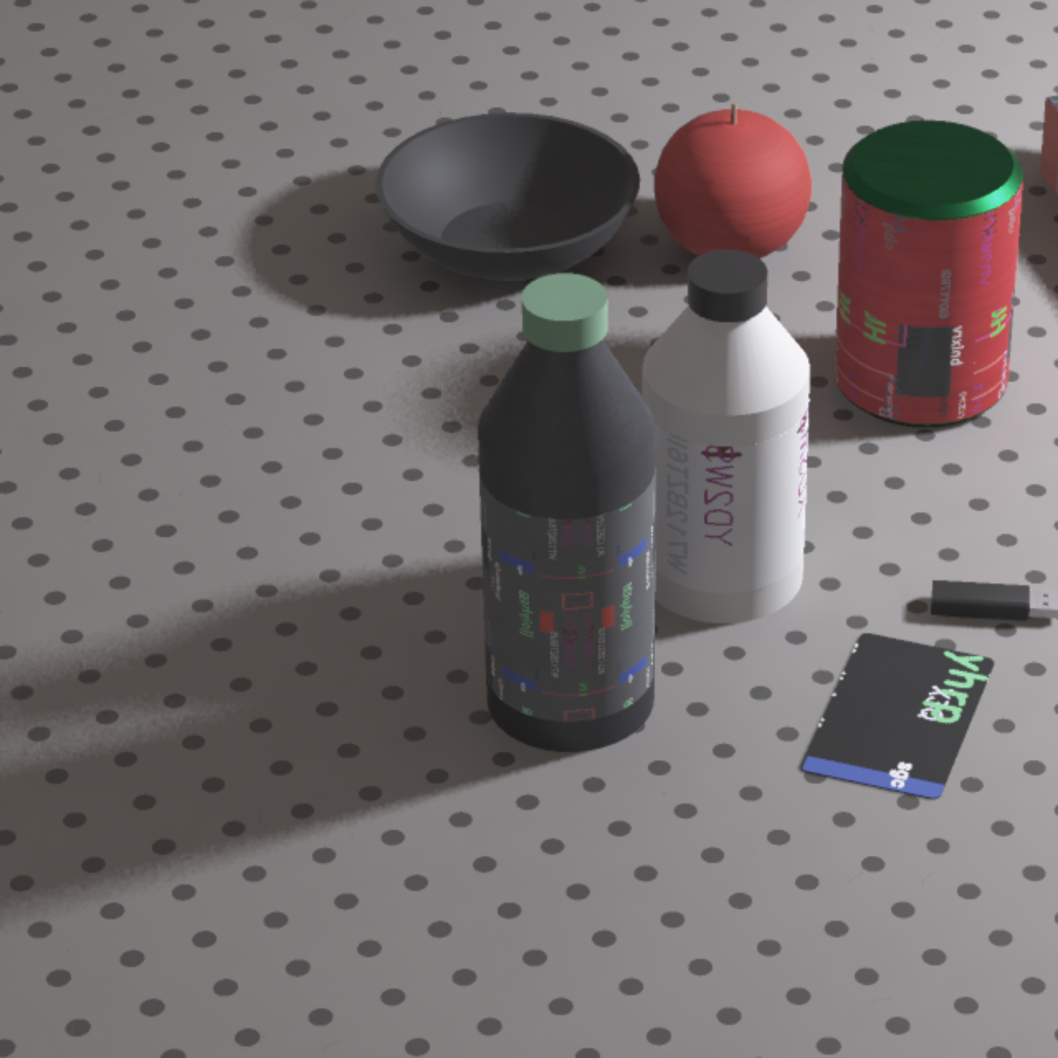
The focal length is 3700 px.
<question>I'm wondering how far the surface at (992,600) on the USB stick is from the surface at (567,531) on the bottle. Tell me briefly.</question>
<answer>Looks like 0.2 metres.</answer>
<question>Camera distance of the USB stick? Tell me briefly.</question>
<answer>Roughly 1.45 metres.</answer>
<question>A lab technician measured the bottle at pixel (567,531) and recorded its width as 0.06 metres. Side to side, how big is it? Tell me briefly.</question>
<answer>0.06 metres wide.</answer>
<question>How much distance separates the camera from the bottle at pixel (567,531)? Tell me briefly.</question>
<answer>Depth: 1.28 metres.</answer>
